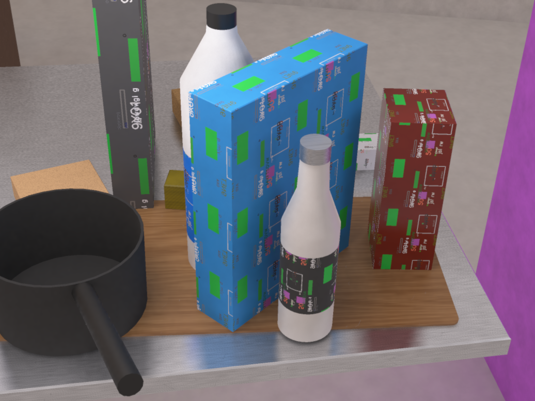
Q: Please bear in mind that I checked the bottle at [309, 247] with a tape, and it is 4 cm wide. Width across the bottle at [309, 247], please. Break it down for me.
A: Real size = 4.0 cm (from the question)
So the width is 4.0 cm.
